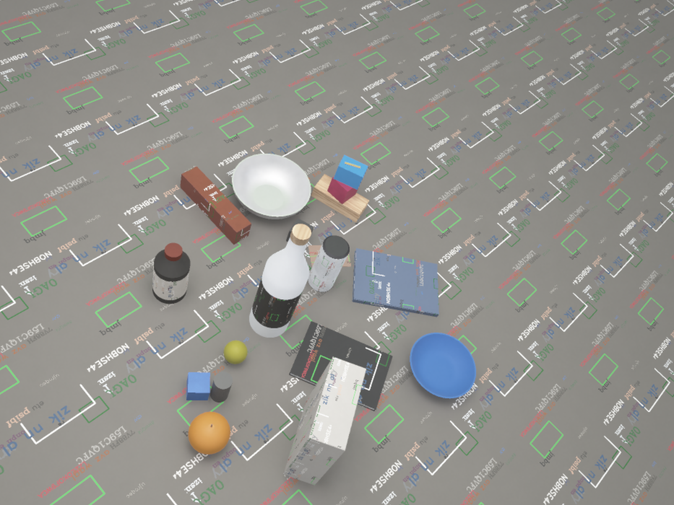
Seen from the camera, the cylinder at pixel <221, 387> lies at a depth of 44 inches.
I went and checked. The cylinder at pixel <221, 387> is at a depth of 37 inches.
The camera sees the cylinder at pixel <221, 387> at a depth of 37 inches.
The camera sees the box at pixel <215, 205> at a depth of 44 inches.
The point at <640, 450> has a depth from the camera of 44 inches.
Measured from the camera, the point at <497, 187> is 54 inches away.
